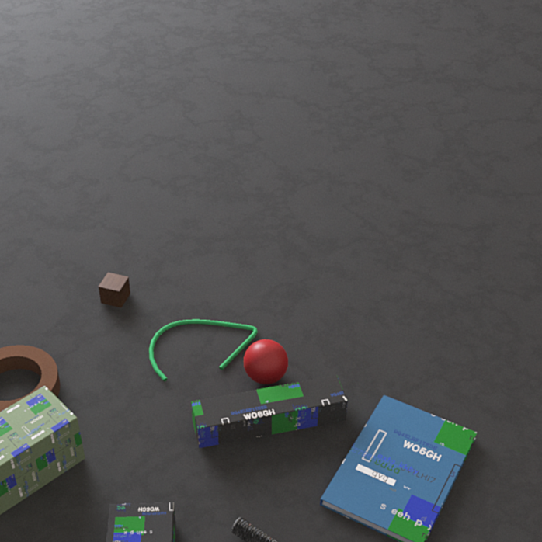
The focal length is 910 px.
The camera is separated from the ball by 1125 mm.
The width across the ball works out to 54 mm.
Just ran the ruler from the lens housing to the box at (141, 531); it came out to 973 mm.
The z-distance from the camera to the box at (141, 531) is 973 mm.
